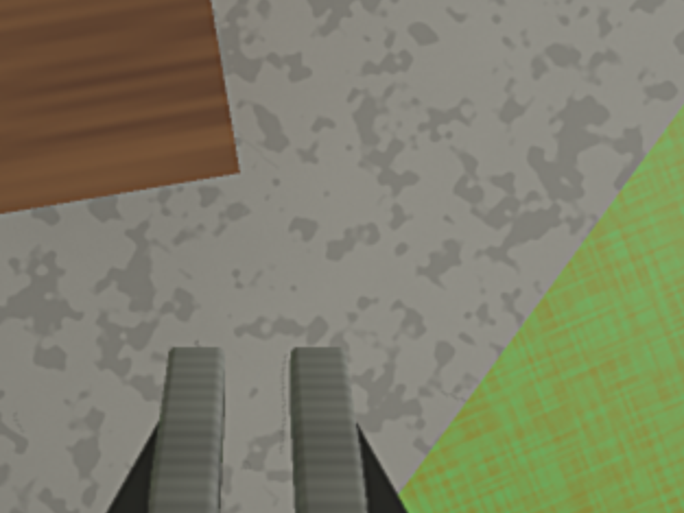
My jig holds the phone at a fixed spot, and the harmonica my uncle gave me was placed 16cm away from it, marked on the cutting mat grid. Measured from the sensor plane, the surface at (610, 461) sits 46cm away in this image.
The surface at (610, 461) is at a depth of 46cm.
